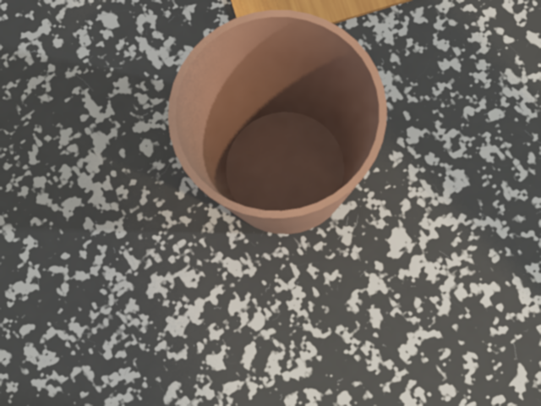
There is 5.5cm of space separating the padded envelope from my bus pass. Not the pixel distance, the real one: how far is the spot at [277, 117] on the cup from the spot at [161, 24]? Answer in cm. Somewhere around 7.6cm.
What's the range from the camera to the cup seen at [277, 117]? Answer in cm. Depth: 56cm.
